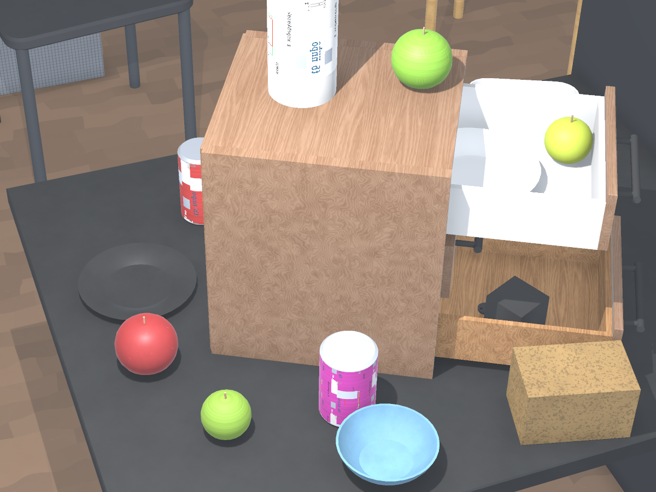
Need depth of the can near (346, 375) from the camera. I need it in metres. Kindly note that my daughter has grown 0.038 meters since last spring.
About 1.71 metres
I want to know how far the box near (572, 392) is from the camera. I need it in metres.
About 1.71 metres
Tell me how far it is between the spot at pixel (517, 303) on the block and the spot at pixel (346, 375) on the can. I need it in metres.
About 0.28 metres
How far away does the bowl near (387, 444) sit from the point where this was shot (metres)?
About 1.75 metres
